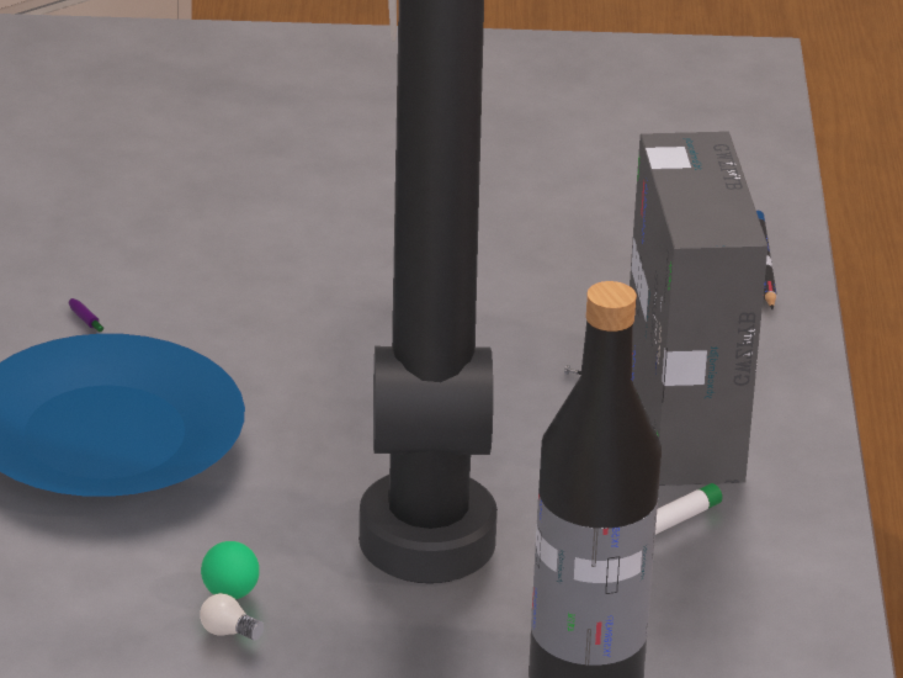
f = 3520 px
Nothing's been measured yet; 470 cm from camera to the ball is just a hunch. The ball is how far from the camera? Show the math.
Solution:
Real size ≈ 3.9 cm
Edges: (201, 570), (259, 570)
Apparent size = 259 − 201 = 58 px
Depth = focal length × real size / apparent size = 3520 × 3.9 / 58 = 236.7 cm
